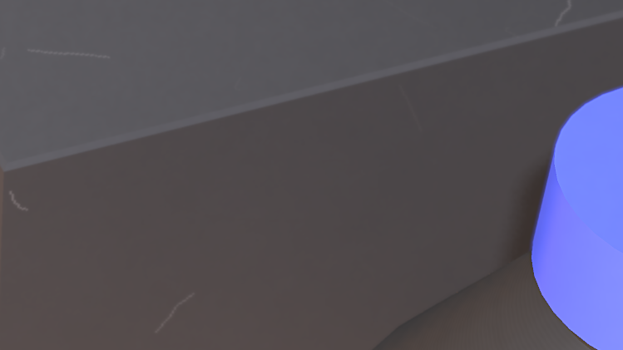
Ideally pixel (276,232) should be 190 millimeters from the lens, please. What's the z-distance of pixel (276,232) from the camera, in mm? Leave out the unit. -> 375
